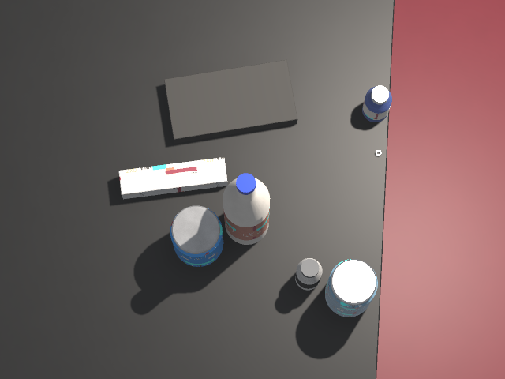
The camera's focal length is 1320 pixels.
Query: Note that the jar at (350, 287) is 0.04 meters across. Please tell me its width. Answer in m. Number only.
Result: 0.04
